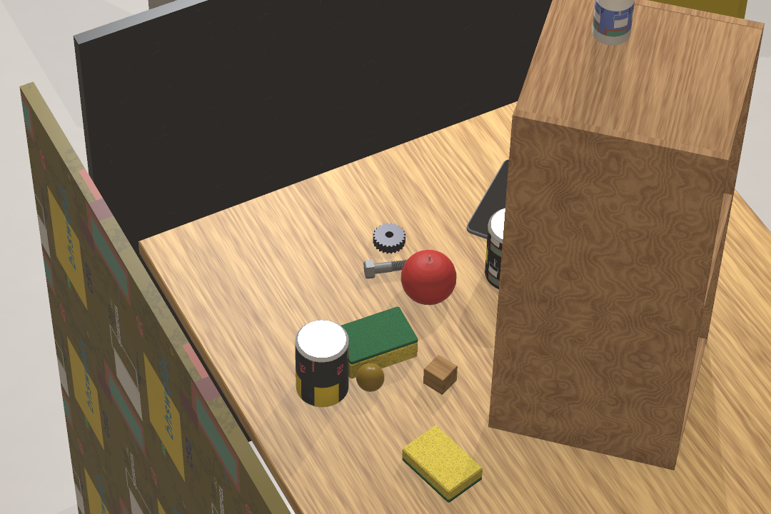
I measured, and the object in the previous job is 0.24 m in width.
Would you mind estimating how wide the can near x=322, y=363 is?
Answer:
0.07 m
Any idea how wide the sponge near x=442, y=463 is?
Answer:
0.07 m
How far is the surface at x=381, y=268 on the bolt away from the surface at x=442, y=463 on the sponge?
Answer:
0.37 m
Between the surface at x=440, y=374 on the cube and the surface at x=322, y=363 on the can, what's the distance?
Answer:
0.18 m
